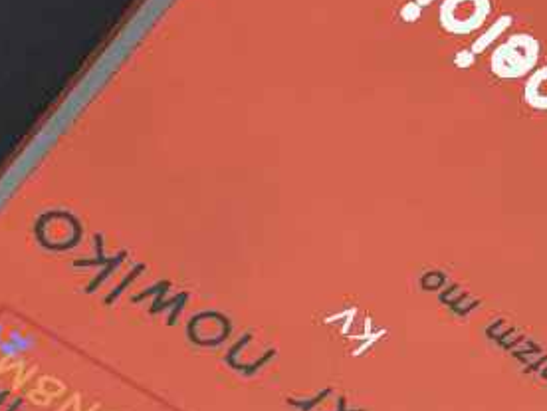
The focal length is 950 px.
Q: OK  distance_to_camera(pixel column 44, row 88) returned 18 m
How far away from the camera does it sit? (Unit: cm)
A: That 18 m doesn't fit this picture. I'd estimate 18.4 cm.
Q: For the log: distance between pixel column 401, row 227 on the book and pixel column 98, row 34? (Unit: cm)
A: 6.7 cm
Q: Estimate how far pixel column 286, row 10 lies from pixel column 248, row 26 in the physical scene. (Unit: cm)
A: 0.6 cm
